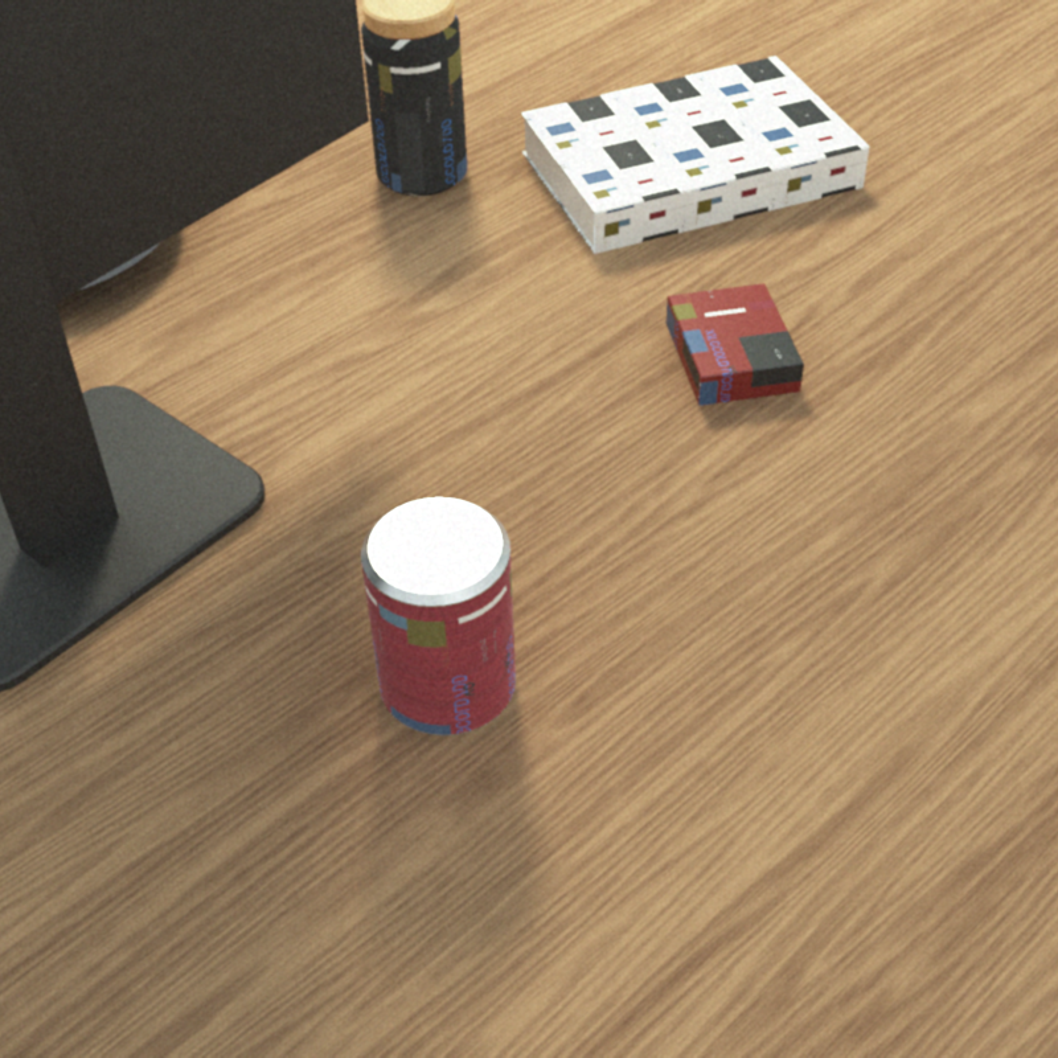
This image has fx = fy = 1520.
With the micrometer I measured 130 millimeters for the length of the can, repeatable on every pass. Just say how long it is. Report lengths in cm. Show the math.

Physical size = 13.0 cm (given)
Answer: 13.0 cm
